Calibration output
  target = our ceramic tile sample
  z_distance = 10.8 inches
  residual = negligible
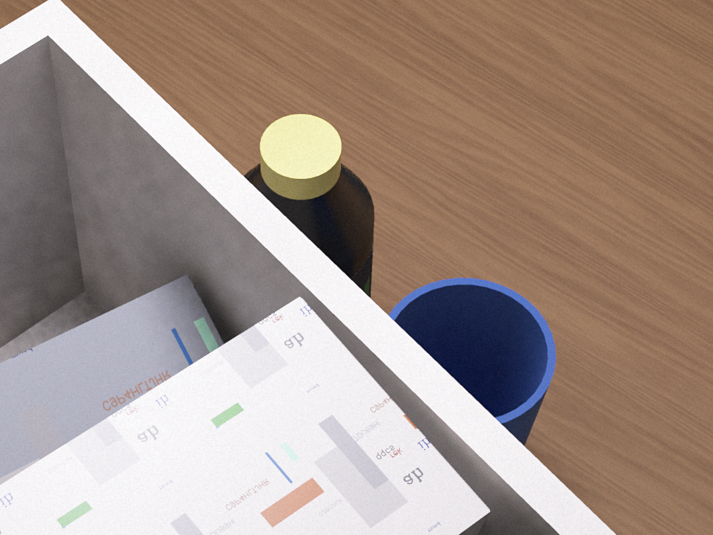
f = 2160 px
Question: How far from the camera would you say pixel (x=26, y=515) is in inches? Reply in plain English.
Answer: Roughly 25.9 inches.

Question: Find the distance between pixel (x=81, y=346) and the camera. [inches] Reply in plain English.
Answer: Depth: 30.2 inches.

